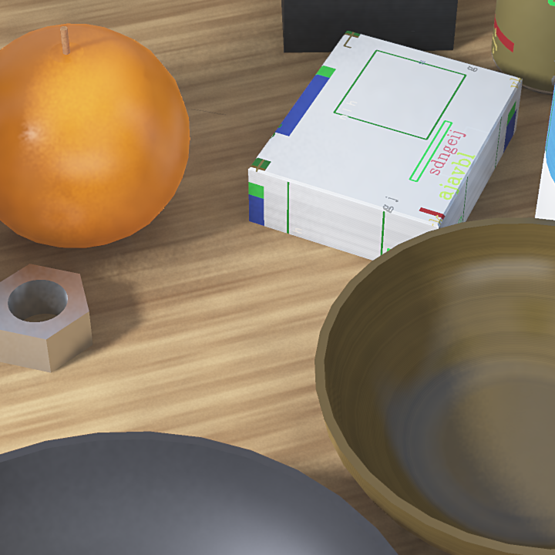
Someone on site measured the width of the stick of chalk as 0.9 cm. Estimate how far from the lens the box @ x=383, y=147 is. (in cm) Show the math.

Actual span ≈ 8.0 cm
Edge pixels: (284, 118), (487, 182)
Span in pixels = √((487 - 284)² + (182 - 118)²) = 213 px
Focal length ≈ 1660 px
Depth = focal length · actual span / span in pixels = 1660 · 8.0 / 213 = 62.3 cm
